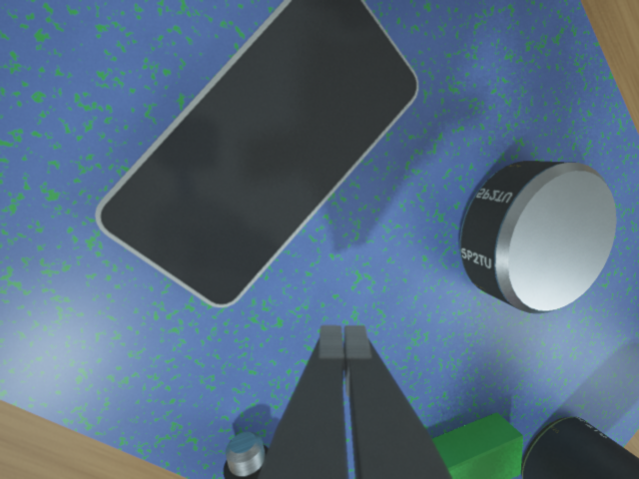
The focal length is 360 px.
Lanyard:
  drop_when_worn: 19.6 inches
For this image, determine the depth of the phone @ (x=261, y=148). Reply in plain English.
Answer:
Depth: 6.1 inches.
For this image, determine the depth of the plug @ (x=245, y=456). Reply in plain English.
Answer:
Roughly 6.9 inches from the viewpoint.
